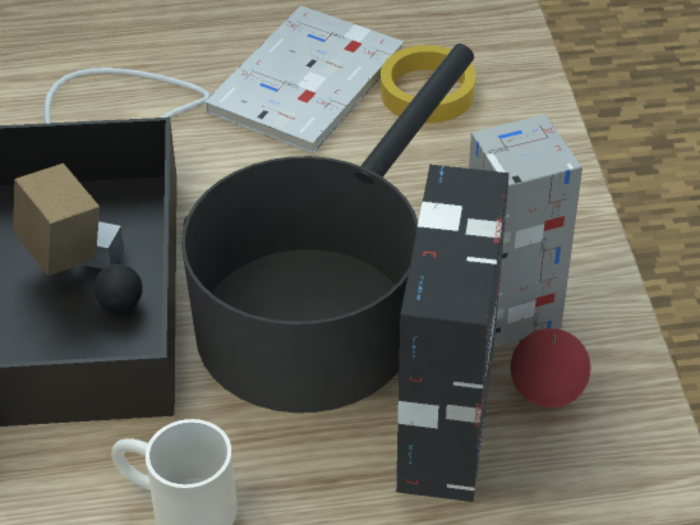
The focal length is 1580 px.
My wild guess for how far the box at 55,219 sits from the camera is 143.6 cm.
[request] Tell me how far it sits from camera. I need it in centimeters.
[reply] 135.9
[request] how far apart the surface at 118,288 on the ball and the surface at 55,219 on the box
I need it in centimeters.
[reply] 8.2
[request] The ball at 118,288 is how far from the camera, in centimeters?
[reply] 138.5
